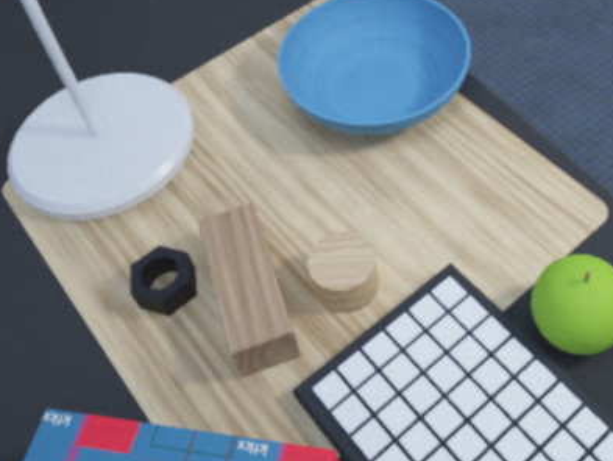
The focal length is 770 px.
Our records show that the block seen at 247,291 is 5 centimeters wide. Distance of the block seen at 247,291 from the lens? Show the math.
Physical size: about 5.0 cm (as stated)
Edge pixels: (218, 299), (277, 281)
Size in pixels = sqrt((277 - 218)^2 + (299 - 281)^2) = 62 px
Depth = focal length * physical size / size in pixels = 770 * 5.0 / 62 = 62.1 cm
